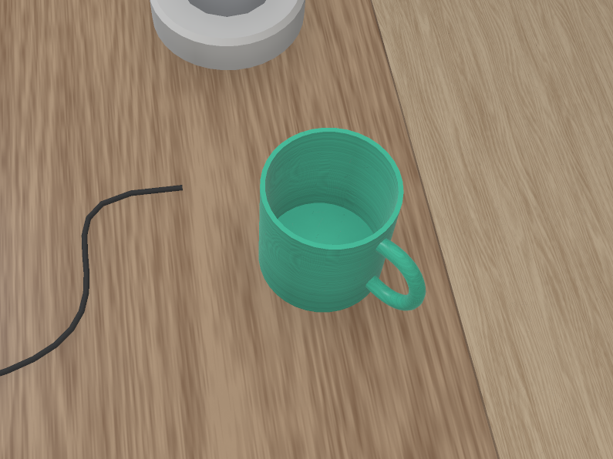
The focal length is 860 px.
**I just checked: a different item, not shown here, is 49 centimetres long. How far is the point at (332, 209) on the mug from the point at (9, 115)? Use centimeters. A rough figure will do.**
25

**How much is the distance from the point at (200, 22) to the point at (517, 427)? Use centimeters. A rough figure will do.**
95

